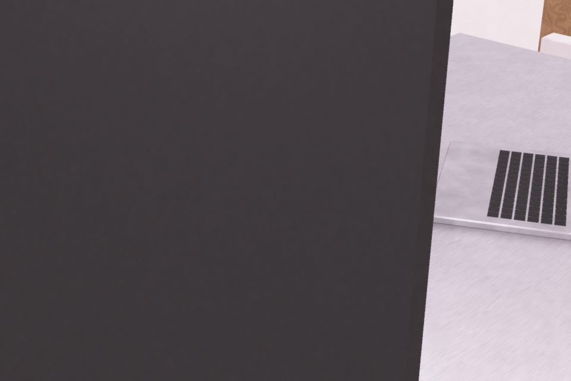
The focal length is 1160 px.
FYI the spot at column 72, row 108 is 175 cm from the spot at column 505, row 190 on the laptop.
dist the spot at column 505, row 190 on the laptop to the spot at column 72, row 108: 175 cm
